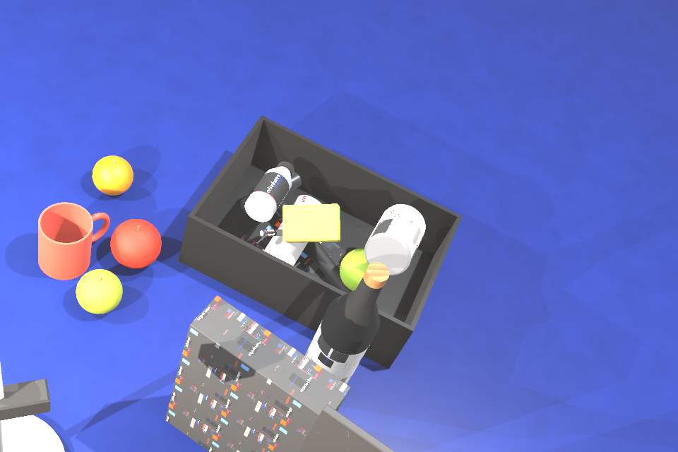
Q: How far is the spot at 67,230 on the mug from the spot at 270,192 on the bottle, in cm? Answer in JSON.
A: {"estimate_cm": 31.9}
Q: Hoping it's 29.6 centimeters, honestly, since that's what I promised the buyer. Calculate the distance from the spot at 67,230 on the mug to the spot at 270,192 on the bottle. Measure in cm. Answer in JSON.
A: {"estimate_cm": 31.9}
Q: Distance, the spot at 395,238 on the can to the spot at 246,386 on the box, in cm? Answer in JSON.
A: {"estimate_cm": 37}
